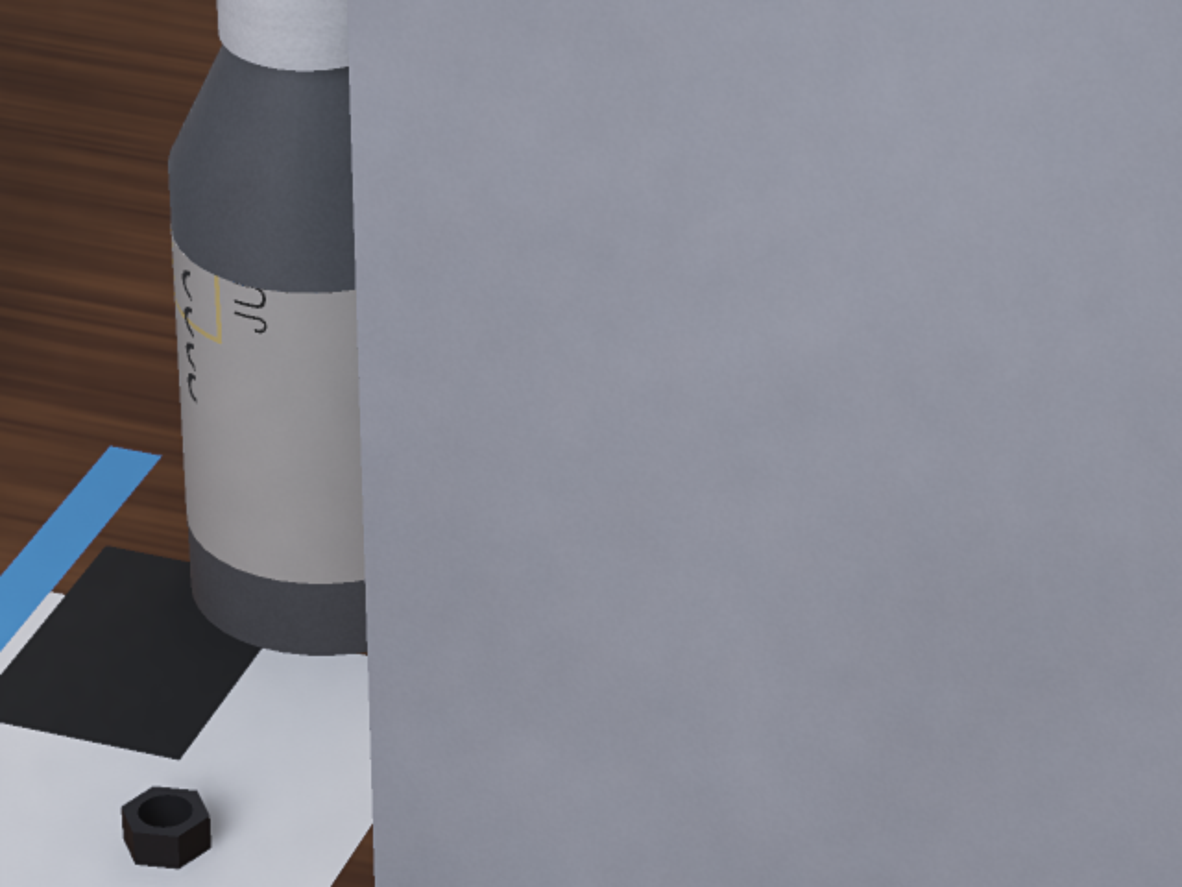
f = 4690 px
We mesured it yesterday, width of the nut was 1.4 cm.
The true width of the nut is 1.4 cm.
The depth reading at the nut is 77.4 cm.
